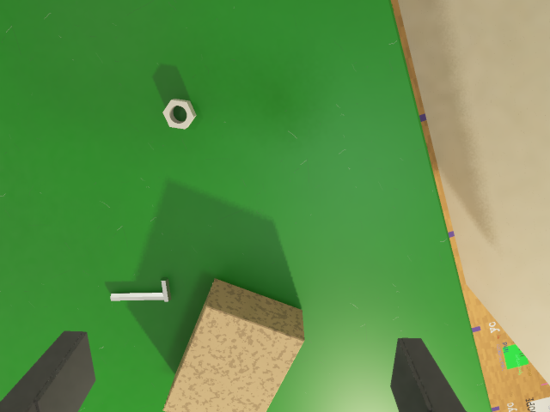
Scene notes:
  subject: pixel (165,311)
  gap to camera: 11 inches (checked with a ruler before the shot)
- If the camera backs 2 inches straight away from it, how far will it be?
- 13 inches.
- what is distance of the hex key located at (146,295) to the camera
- 10.6 inches.
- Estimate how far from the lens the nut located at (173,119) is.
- 8.9 inches.
